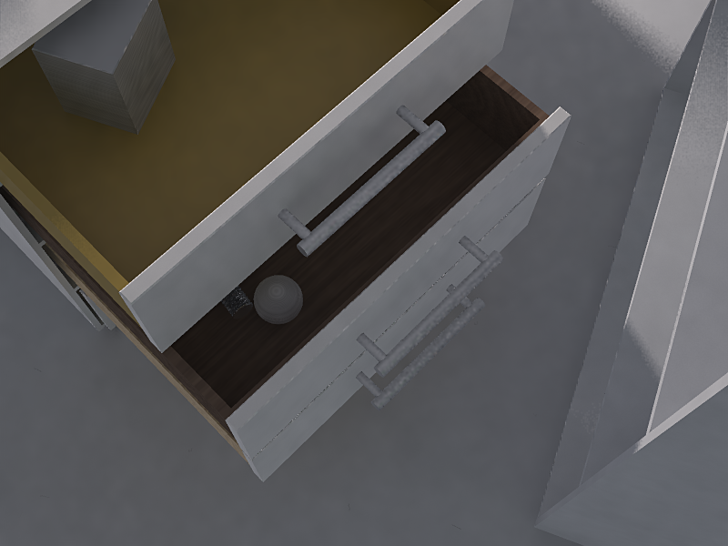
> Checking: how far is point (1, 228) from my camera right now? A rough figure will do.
1.07 metres
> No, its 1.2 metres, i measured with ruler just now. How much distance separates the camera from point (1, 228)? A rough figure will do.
1.2 metres
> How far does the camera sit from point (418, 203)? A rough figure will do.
0.93 metres
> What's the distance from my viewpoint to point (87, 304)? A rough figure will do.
1.16 metres
